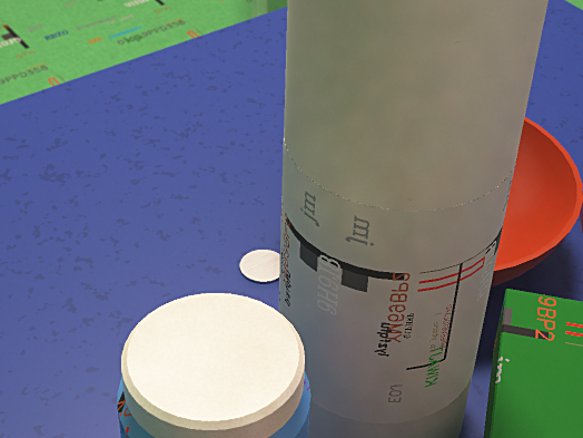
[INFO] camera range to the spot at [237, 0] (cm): 266.5
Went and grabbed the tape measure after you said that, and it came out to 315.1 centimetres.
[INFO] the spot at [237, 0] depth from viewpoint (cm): 315.1
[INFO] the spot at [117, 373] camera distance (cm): 61.3
